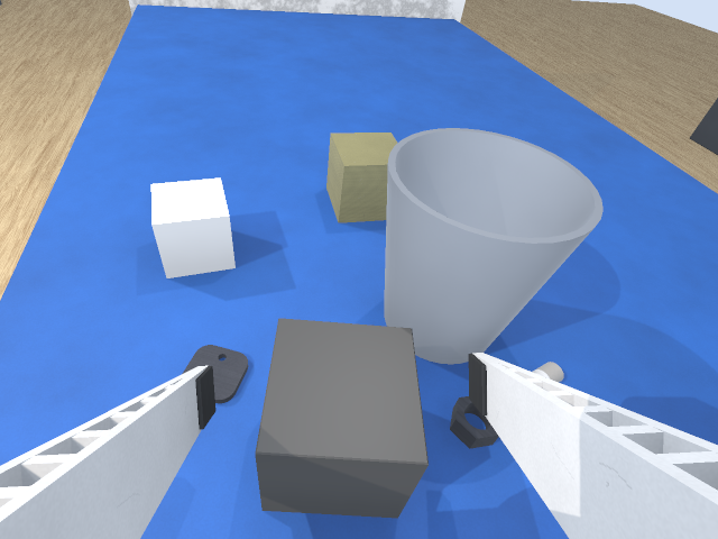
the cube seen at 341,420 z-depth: 132 mm.
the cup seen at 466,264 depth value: 157 mm.
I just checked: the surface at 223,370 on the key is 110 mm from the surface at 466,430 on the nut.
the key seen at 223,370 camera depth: 190 mm.
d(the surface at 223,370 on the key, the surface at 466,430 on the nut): 110 mm.
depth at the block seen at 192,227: 214 mm.
